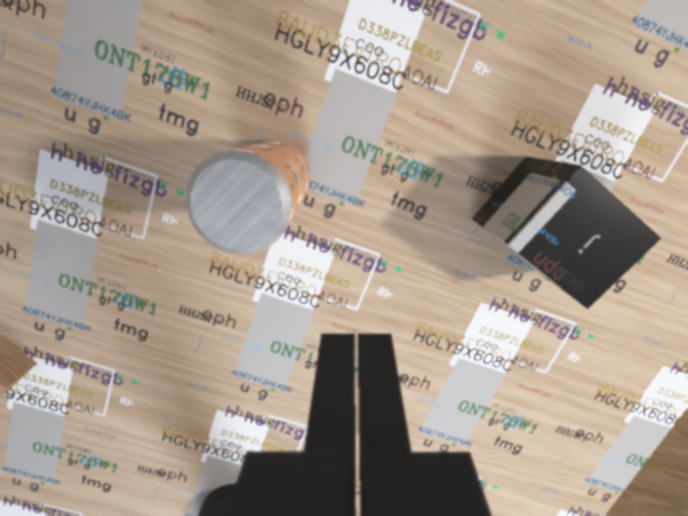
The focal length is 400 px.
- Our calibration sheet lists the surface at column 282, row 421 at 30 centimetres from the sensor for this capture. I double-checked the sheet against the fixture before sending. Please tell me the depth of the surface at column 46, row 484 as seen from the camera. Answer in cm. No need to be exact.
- 32 centimetres.
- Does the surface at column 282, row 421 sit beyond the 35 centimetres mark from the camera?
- No.
